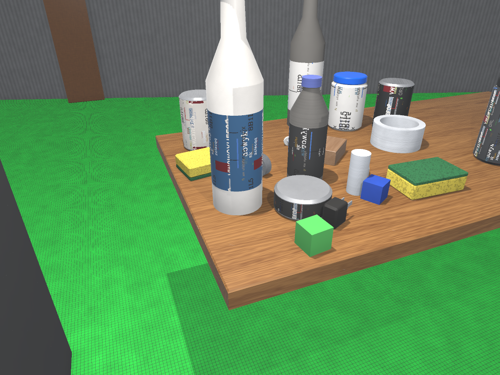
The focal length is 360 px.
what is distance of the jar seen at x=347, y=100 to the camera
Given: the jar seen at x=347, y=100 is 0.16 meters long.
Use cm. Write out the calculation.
True span = 16.0 cm (given)
Edges: (342, 131), (351, 72)
Span in pixels = √((351 − 342)² + (131 − 72)²) = 60 px
Distance = focal length × true span / span in pixels = 360 × 16.0 / 60 = 96.0 cm
